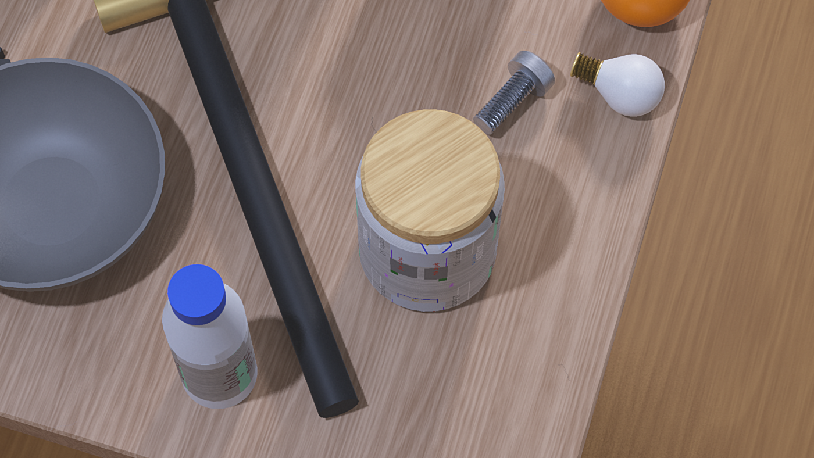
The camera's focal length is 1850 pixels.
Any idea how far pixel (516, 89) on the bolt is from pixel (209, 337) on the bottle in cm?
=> 27.7 centimetres
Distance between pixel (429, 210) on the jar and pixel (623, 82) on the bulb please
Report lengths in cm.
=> 19.1 centimetres
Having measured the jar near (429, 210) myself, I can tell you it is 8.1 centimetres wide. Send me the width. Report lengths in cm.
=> 8.1 centimetres
